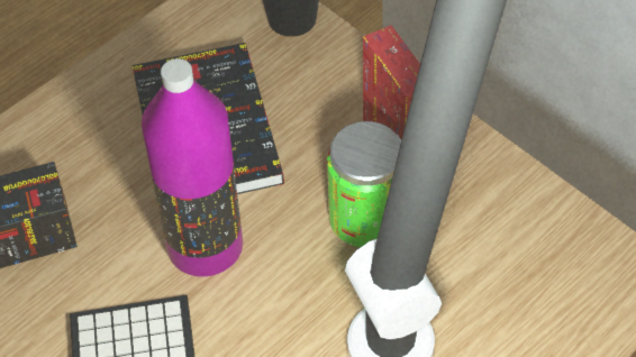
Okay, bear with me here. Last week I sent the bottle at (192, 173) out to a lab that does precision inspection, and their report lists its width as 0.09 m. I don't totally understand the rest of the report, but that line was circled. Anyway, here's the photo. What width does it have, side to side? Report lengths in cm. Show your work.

True size = 9.0 cm (your figure)
No estimate is needed, so the answer is 9.0 cm.
